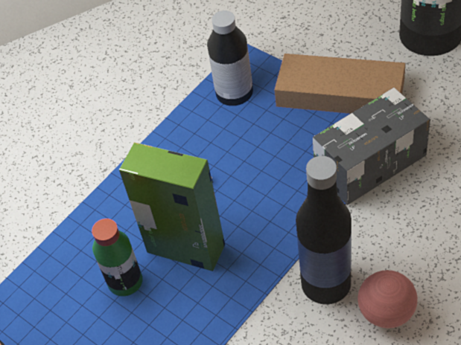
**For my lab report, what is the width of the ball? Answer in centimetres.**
6.5 cm.

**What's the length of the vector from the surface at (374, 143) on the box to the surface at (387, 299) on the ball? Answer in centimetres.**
21.1 cm.

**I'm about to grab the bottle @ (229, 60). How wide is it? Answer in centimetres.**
5.2 cm.

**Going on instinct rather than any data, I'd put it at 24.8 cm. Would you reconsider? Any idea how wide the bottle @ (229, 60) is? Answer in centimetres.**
5.2 cm.

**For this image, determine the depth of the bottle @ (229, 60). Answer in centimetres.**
122 cm.

